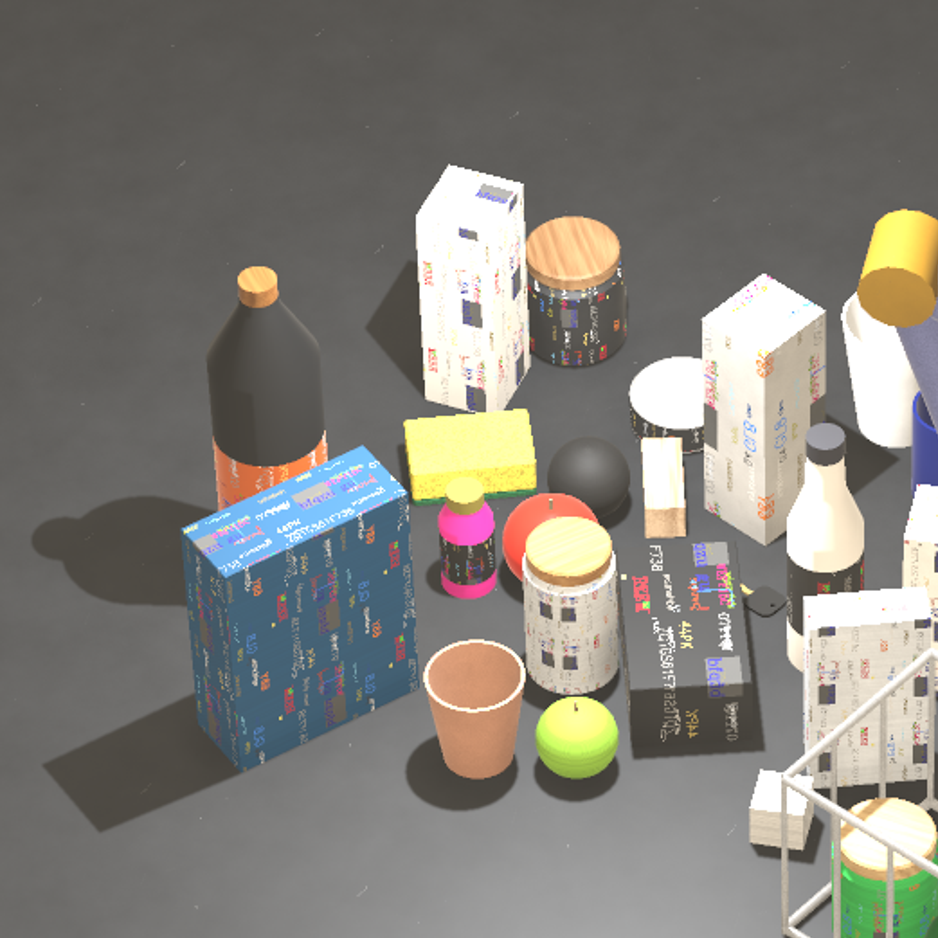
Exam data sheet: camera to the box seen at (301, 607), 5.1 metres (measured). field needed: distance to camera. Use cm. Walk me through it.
Depth = 510.0 cm (from the question)
There's nothing to calculate: the depth is 510.0 cm.
